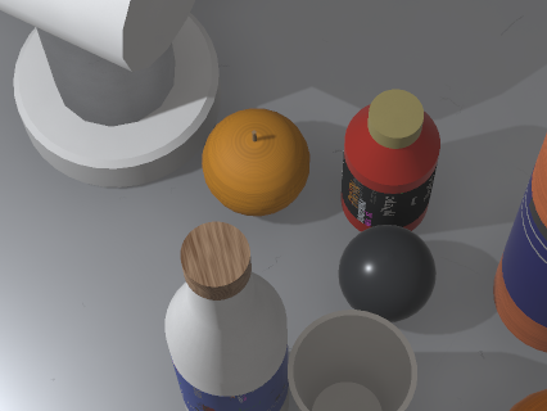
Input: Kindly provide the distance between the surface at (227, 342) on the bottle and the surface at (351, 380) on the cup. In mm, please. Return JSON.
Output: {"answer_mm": 176}
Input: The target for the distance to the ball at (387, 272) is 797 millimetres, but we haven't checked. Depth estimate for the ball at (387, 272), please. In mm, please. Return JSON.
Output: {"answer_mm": 769}
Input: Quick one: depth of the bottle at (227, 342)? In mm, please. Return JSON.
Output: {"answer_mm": 637}
